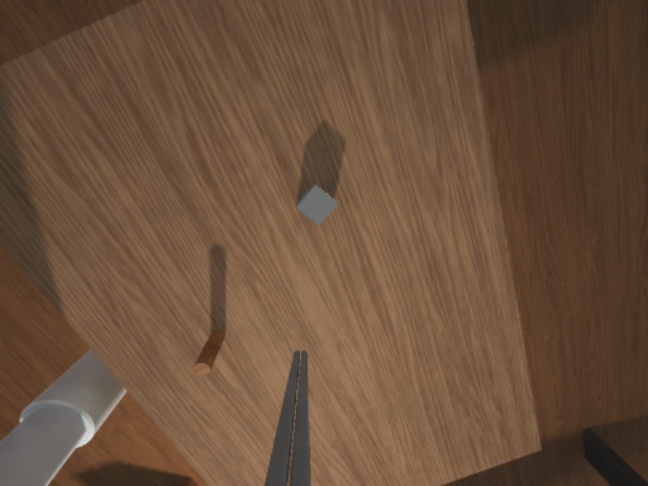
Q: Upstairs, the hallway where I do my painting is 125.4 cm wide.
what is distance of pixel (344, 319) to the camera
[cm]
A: 35.7
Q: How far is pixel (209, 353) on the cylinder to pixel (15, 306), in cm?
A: 129.3
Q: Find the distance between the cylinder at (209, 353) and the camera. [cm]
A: 30.3
